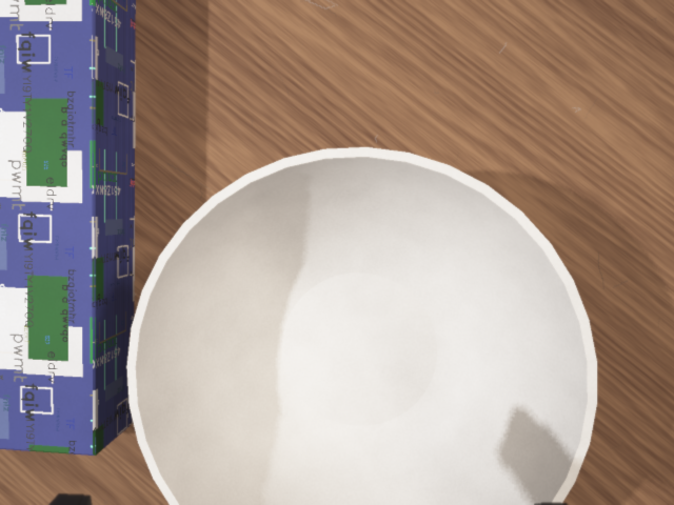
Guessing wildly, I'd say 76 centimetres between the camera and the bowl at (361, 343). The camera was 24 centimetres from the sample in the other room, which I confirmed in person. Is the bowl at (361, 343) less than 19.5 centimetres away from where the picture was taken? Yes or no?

no

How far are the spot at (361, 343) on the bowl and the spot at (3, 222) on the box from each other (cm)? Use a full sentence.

Measured point to point, the spot at (361, 343) on the bowl and the spot at (3, 222) on the box are 14.6 centimetres apart.

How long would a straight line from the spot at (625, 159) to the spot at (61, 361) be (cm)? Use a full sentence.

Going straight from the spot at (625, 159) to the spot at (61, 361) covers 23.1 centimetres.

